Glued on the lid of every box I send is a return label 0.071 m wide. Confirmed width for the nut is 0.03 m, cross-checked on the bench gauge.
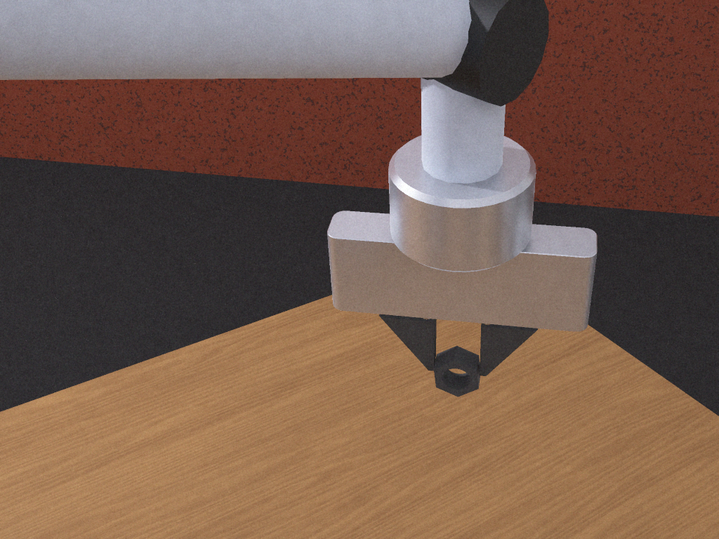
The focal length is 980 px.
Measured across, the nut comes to 0.03 m.
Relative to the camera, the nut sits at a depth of 0.67 m.
